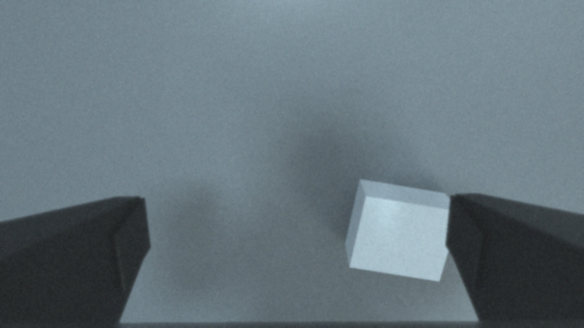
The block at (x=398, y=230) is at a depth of 19.1cm.
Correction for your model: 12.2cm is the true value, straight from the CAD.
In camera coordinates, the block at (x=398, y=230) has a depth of 12.2cm.
